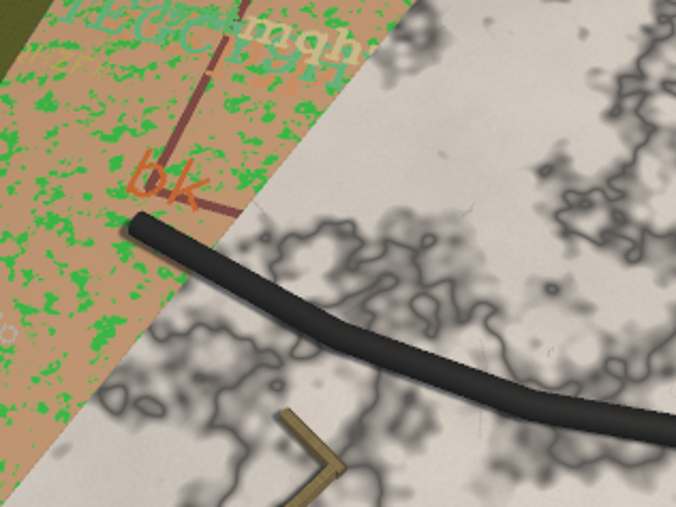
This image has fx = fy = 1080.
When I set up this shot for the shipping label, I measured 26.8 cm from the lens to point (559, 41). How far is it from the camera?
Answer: 26.8 cm
